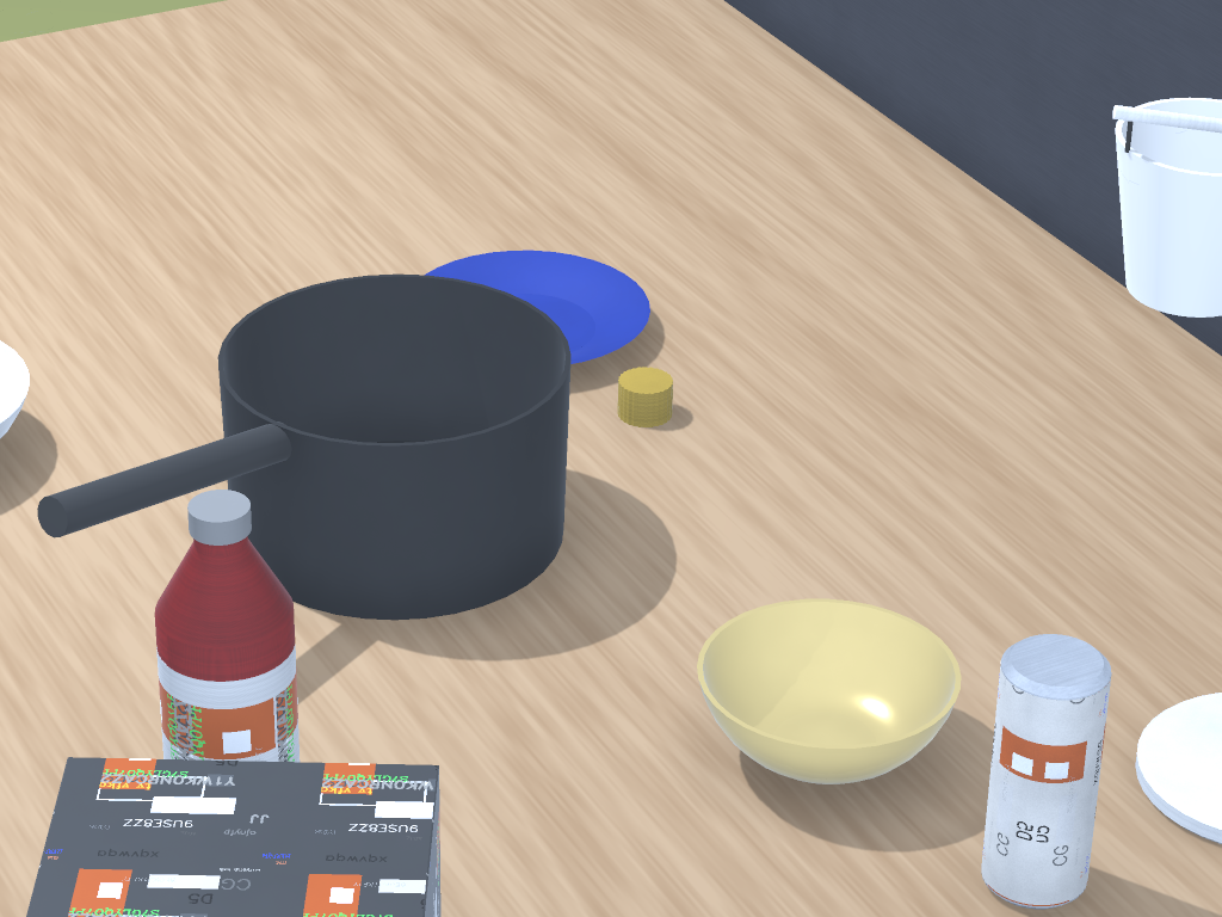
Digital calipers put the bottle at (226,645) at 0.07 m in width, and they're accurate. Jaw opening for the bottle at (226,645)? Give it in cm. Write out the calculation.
Physical size ≈ 7.0 cm (from the question)
There's nothing to calculate: the width is 7.0 cm.
